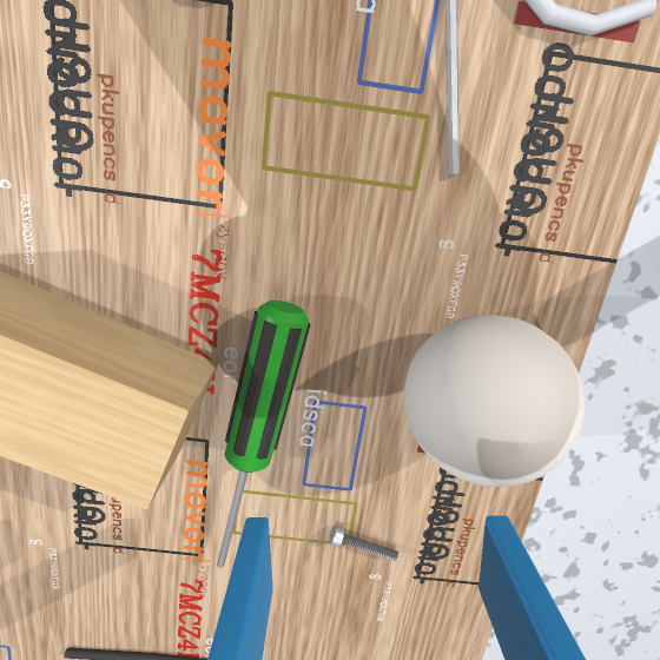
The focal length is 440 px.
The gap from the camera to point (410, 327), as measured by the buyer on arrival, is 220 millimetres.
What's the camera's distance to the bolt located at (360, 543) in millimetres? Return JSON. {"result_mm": 253}
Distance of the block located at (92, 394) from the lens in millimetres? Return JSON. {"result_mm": 176}
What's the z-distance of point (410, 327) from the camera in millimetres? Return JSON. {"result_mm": 220}
